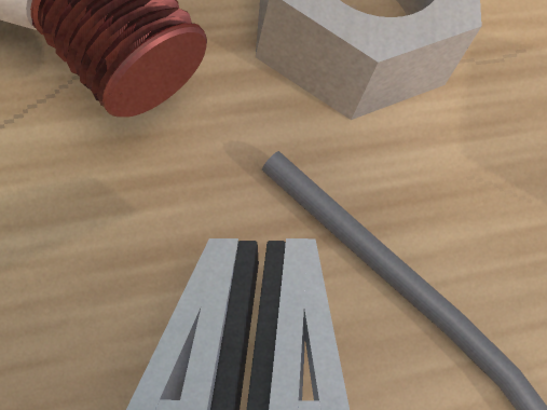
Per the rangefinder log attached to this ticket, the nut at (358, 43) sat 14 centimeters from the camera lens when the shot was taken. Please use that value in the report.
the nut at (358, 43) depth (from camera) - 14 centimeters
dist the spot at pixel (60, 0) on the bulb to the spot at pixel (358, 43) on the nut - 4.8 centimeters
